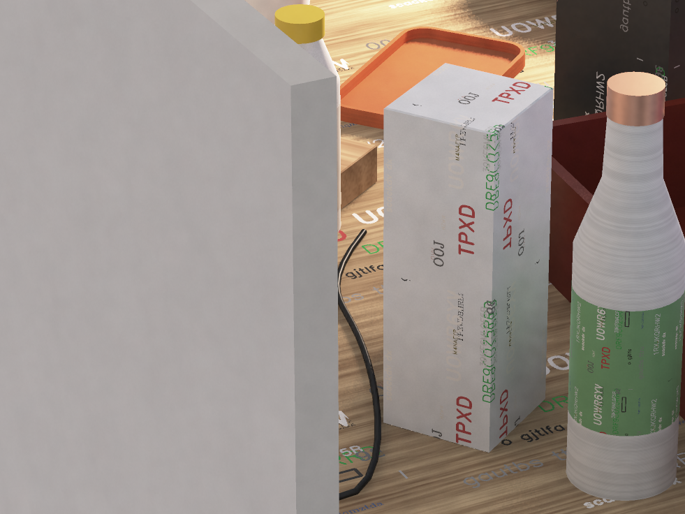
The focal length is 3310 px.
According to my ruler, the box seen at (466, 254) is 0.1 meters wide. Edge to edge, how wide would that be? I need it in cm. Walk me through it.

Actual span ~ 10.0 cm (as stated)
So the width is 10.0 cm.
